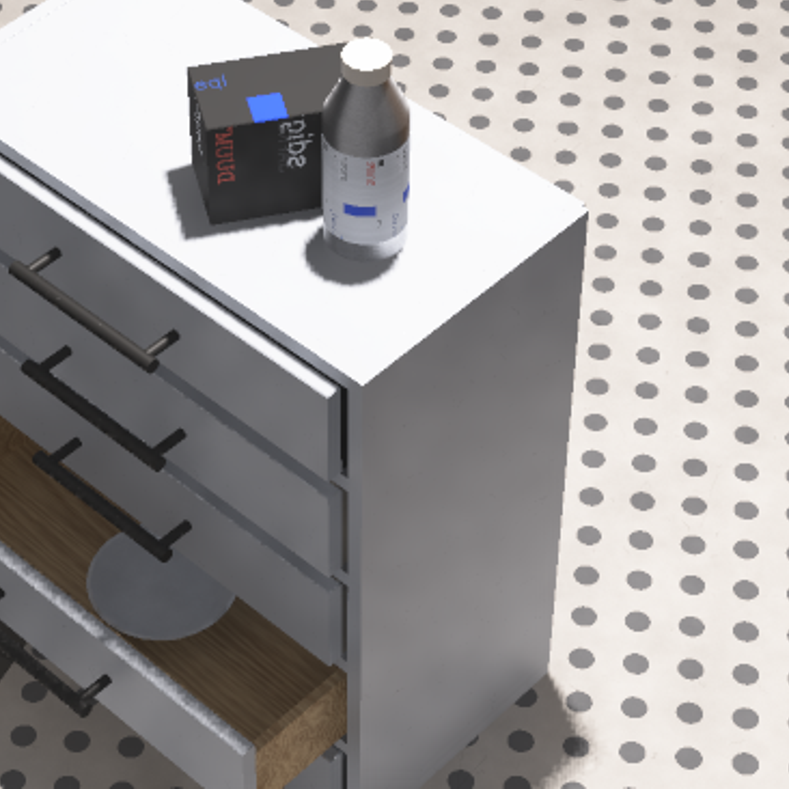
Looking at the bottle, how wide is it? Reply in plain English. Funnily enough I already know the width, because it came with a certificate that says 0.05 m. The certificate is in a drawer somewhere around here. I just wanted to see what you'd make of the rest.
The true width of the bottle is 0.05 m.
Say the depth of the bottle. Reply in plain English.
The range from the camera to the bottle is 1.55 m.
